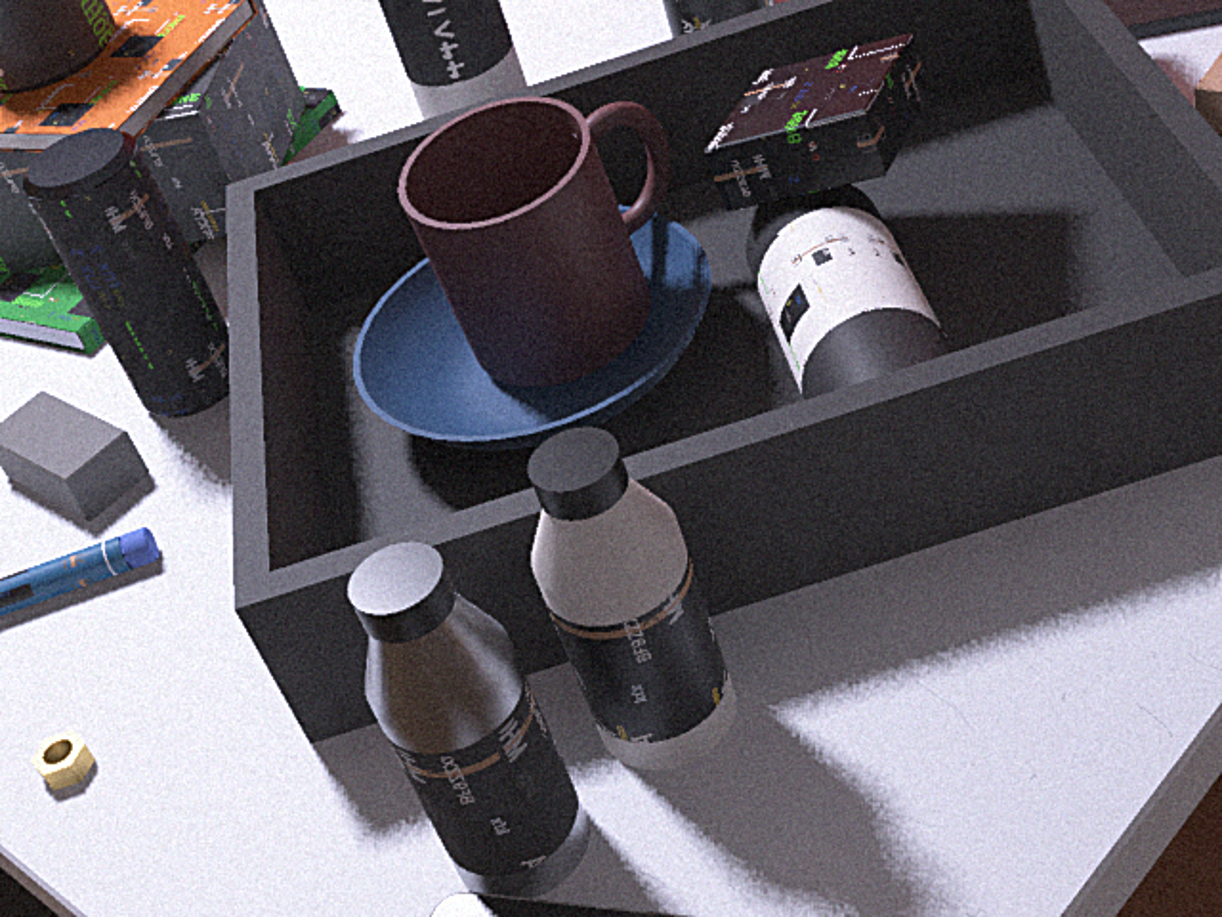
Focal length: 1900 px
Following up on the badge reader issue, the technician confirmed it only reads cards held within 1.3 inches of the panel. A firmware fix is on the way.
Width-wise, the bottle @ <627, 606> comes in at 1.9 inches.
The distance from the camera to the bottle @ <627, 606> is 24.2 inches.
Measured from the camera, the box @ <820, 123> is 30.1 inches away.
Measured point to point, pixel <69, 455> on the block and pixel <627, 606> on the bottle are 13.9 inches apart.
